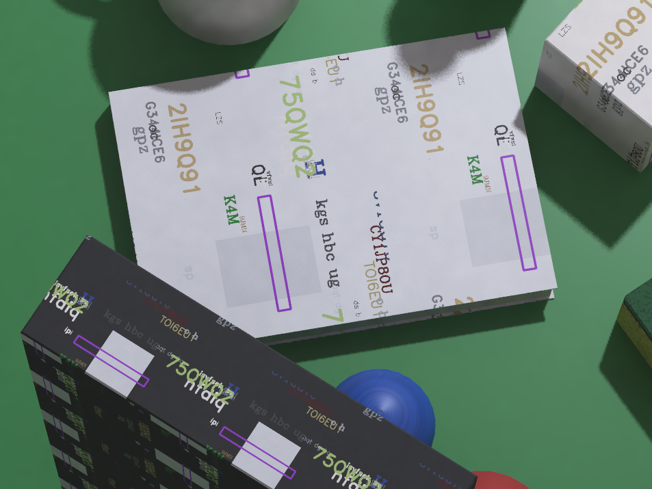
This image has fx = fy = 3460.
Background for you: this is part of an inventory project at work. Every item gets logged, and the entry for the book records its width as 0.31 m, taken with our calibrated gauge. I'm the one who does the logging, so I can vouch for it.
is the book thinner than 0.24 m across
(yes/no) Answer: no
